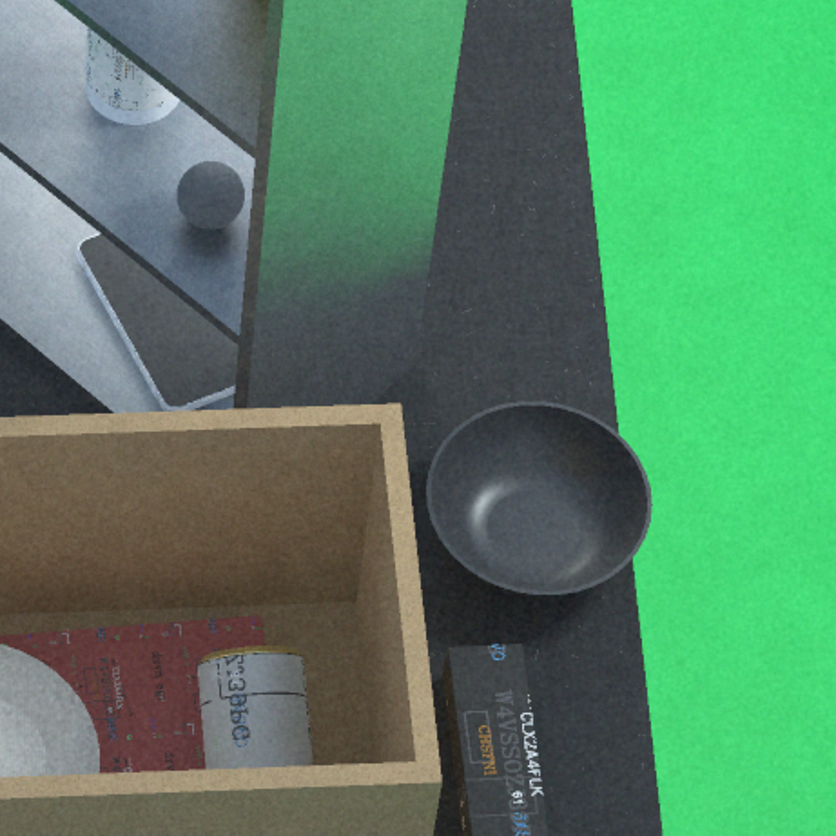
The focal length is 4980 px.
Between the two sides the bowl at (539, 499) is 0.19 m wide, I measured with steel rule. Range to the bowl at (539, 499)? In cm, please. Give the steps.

True size ≈ 19.0 cm (given)
Endpoints: (464, 423), (614, 573)
Size in the image = √((614 - 464)² + (573 - 423)²) = 212 px
Depth = focal length × true size / size in the image = 4980 × 19.0 / 212 = 446.3 cm
